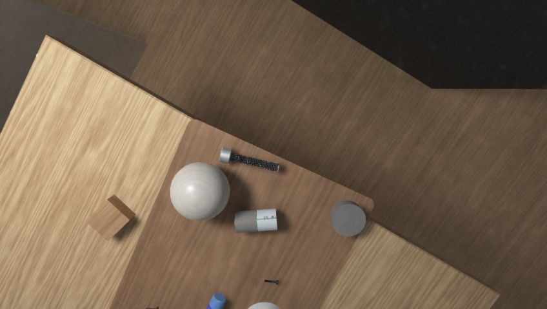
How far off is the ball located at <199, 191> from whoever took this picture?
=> 37.7 cm.
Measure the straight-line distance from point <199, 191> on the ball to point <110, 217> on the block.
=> 13.4 cm.
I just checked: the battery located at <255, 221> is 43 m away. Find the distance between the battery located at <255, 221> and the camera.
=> About 42.6 cm, going by the photo. Is 43 m a typo?
